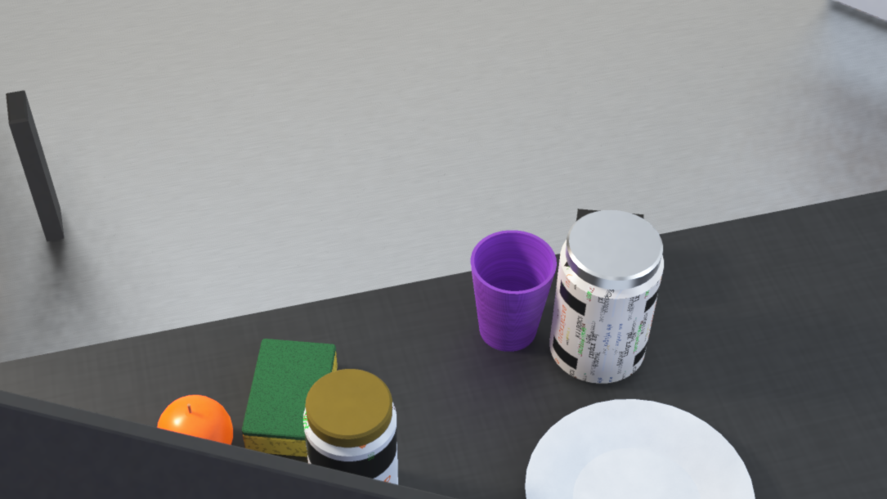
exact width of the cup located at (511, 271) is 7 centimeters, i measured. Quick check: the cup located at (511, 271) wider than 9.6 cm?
No.

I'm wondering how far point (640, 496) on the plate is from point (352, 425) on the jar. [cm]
Around 27.9 cm.

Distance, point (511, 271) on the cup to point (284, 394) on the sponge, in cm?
Around 24.5 cm.

